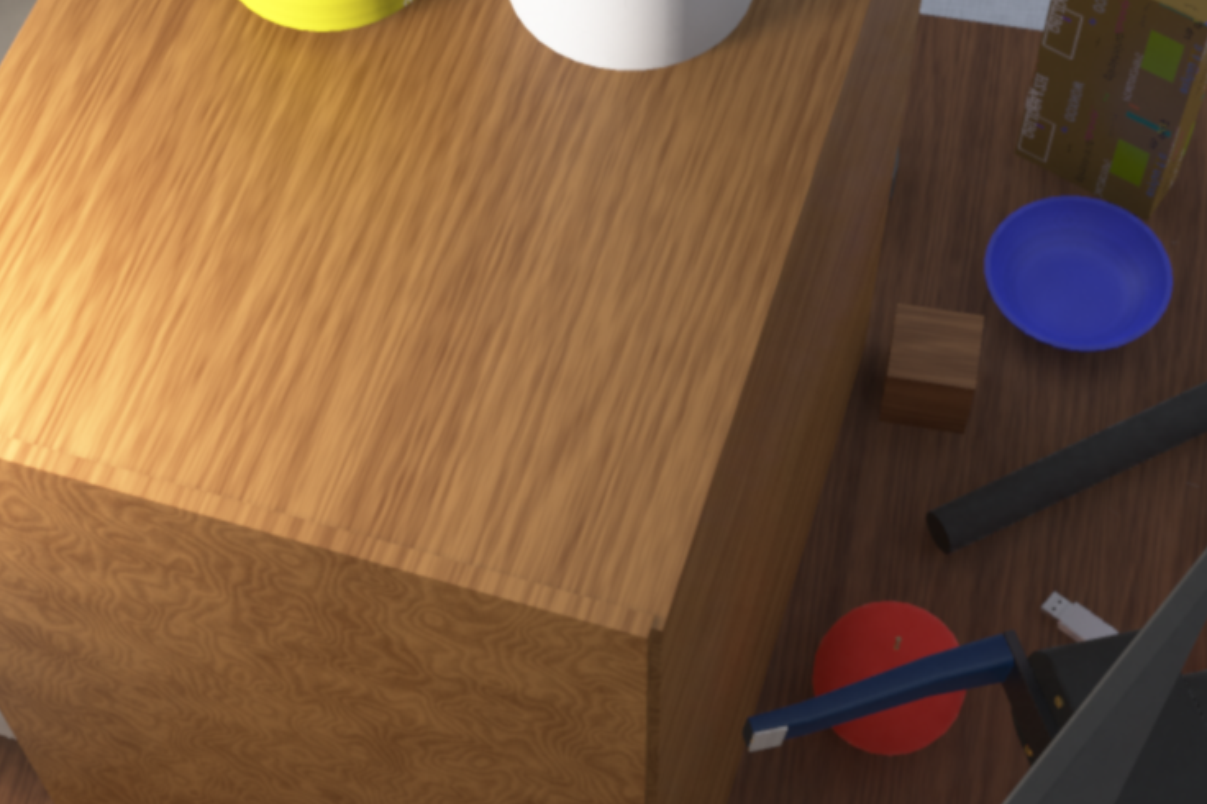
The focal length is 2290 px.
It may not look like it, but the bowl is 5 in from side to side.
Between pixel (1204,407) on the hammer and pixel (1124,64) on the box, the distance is 9 in.
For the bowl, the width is 5 in.
